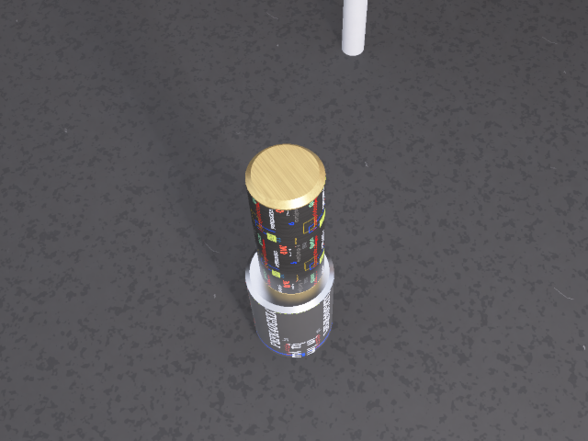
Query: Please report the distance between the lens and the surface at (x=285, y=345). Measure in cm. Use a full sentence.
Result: The z-distance from the camera to the surface at (x=285, y=345) is 58.3 centimetres.
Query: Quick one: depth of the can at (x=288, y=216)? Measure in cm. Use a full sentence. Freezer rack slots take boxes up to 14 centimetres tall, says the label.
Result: In camera coordinates, the can at (x=288, y=216) has a depth of 42.1 centimetres.
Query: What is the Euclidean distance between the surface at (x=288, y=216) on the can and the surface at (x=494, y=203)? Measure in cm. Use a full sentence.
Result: The distance from the surface at (x=288, y=216) on the can to the surface at (x=494, y=203) is 35.1 centimetres.
